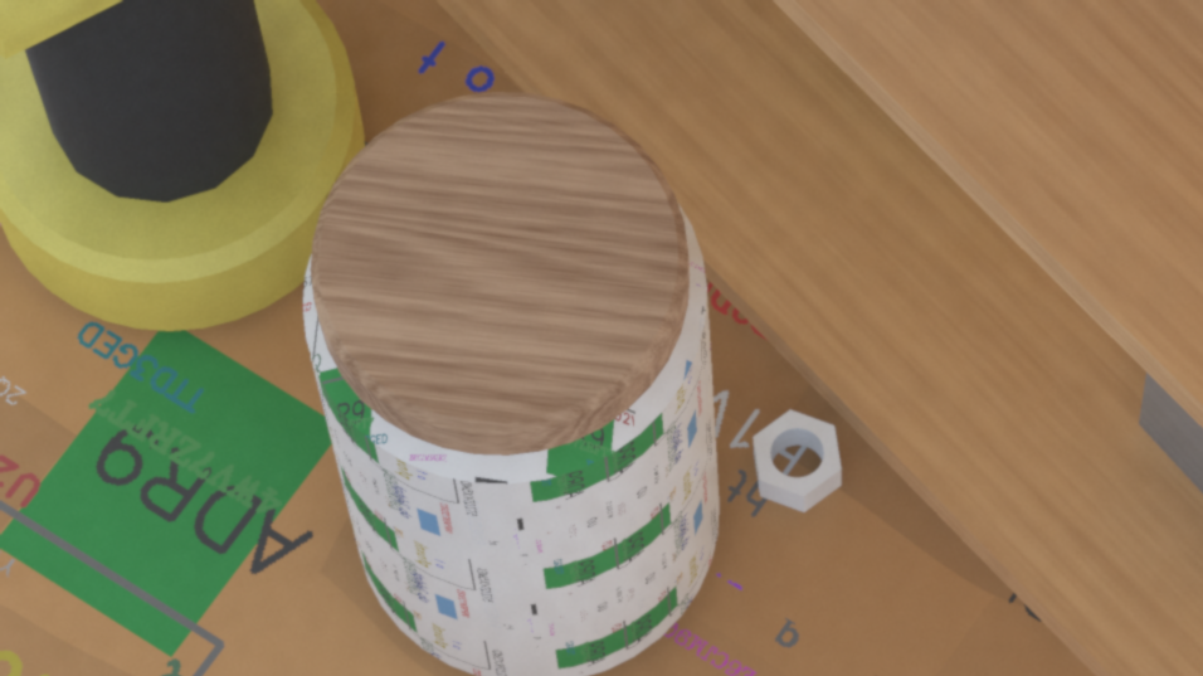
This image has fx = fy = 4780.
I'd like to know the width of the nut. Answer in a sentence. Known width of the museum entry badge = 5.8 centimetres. The true width of the nut is 1.9 centimetres.
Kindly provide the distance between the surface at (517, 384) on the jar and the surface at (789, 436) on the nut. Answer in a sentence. A string stretched from the surface at (517, 384) on the jar to the surface at (789, 436) on the nut would measure 15.8 centimetres.
